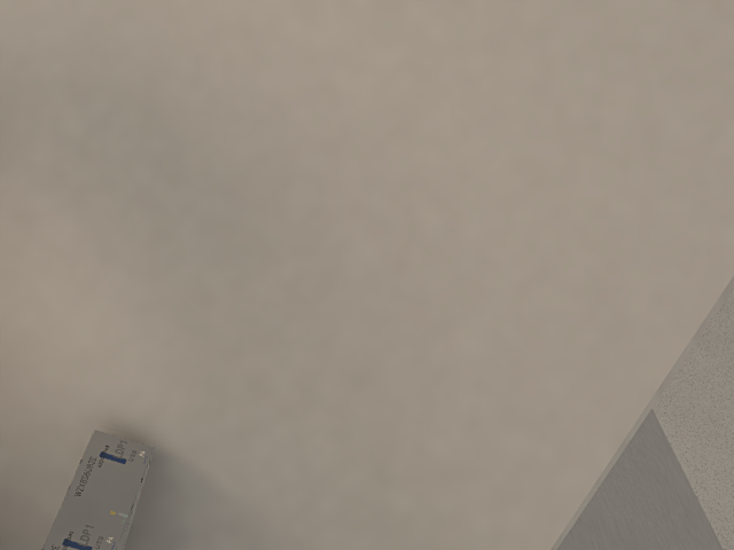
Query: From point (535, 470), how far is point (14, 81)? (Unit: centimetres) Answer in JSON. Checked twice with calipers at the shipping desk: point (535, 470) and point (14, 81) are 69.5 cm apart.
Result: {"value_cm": 69.5}
